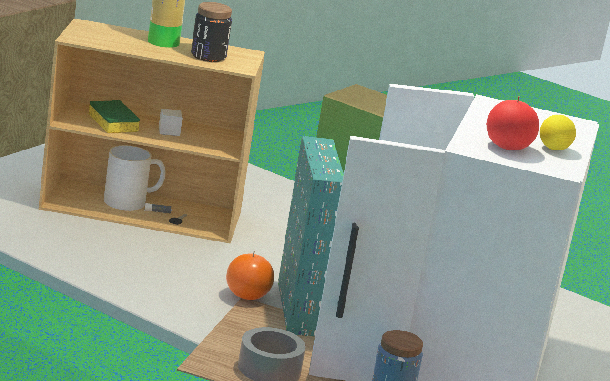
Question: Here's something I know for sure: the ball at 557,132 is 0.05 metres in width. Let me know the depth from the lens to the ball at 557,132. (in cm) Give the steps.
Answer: True span = 5.0 cm (as stated)
Edge pixels: (542, 124), (573, 140)
Span in the image = √((573 - 542)² + (140 - 124)²) = 35 px
Focal length ≈ 1610 px
Distance from the camera = focal length · true span / span in the image = 1610 · 5.0 / 35 = 230.0 cm
